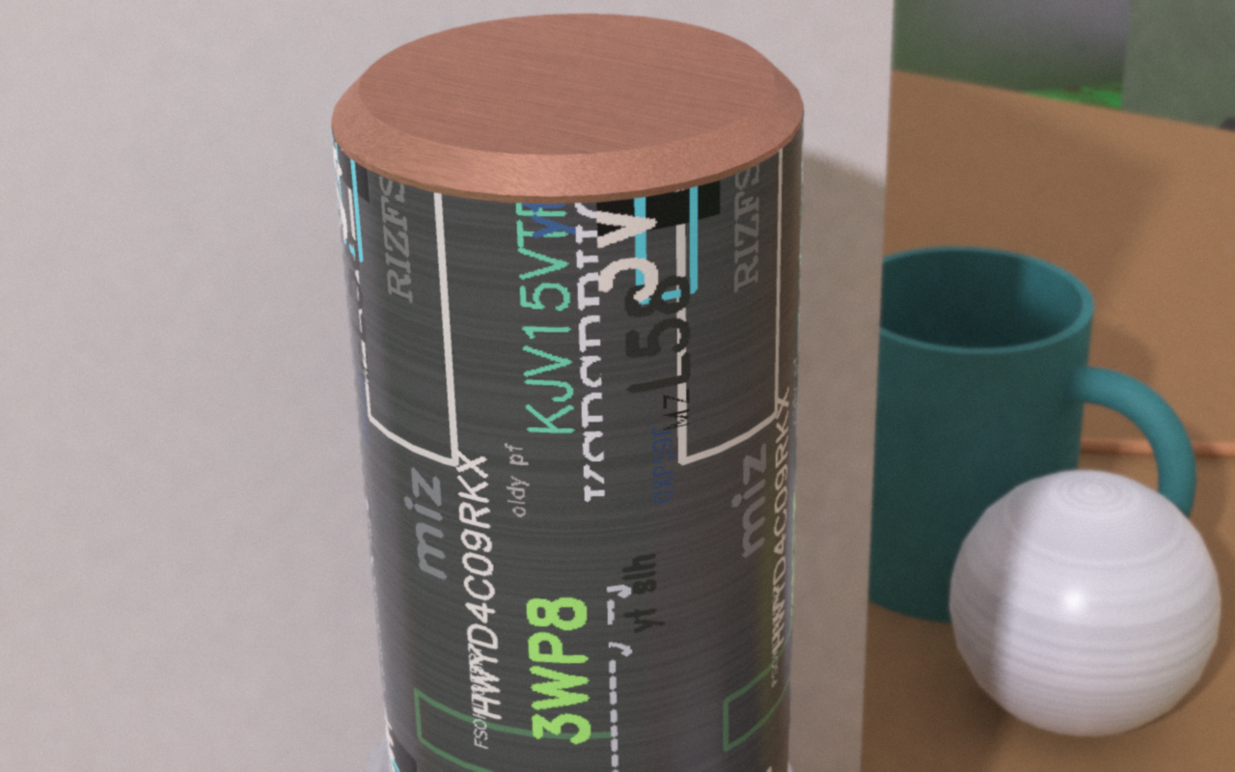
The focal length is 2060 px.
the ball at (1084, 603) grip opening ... 2.6 inches
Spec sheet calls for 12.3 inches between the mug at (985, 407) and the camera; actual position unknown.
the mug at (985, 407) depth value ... 21.3 inches
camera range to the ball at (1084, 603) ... 19.3 inches
